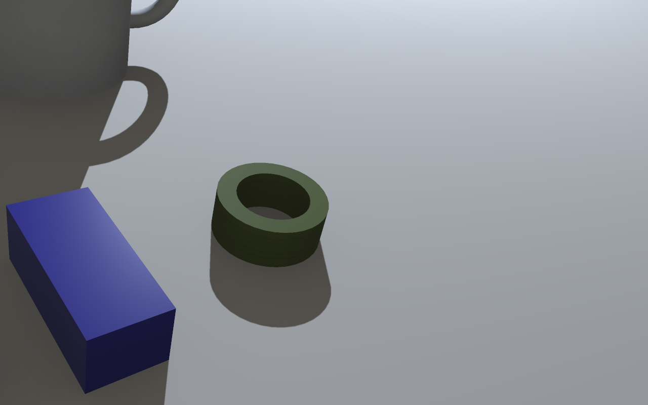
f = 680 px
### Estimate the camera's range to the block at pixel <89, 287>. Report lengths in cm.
Seen from the camera, the block at pixel <89, 287> lies at a depth of 21.7cm.

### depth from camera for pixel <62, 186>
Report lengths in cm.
Pixel <62, 186> sits 29.3cm from the camera.

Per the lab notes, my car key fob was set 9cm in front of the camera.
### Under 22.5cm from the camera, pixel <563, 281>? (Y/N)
N

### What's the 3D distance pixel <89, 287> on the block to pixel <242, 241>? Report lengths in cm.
The 3D distance between pixel <89, 287> on the block and pixel <242, 241> comes to 7.3cm.

